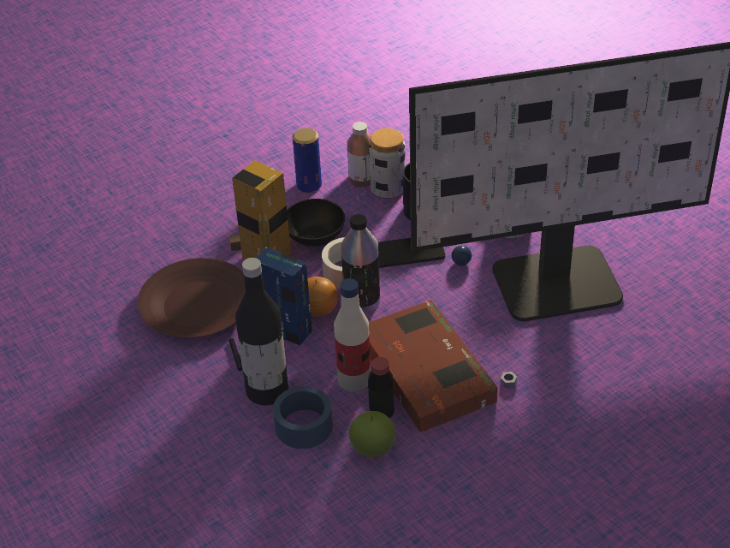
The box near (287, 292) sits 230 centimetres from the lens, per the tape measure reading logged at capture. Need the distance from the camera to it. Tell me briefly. The stated value is 230 centimetres.
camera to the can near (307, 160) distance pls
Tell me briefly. The depth is 264 centimetres.
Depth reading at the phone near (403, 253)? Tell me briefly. 254 centimetres from the camera.
